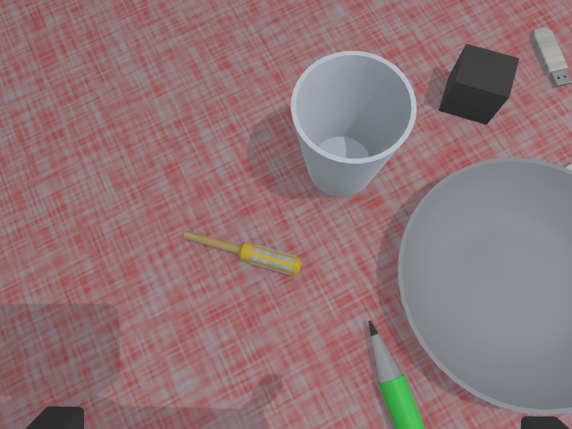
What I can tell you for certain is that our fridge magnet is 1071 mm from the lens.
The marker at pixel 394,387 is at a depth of 311 mm.
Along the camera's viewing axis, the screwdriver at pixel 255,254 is 343 mm out.
